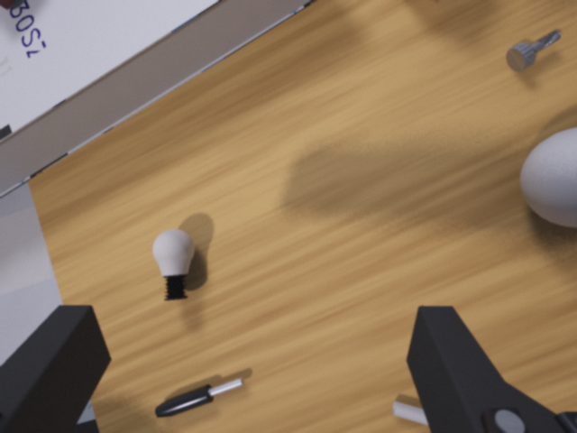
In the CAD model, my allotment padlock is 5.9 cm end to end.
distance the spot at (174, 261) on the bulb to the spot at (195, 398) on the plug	6.6 cm
